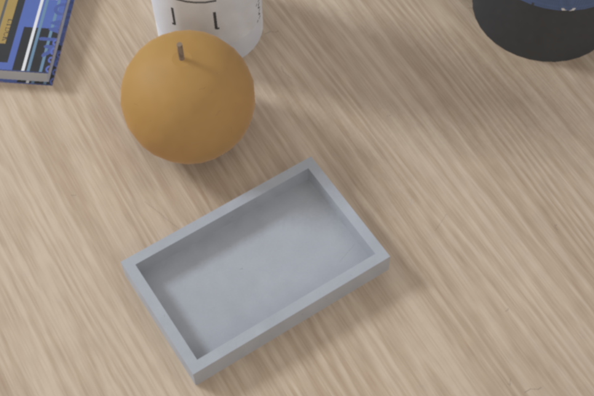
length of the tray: 10.4 cm
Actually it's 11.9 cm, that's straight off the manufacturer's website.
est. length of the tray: 11.9 cm
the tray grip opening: 7.6 cm
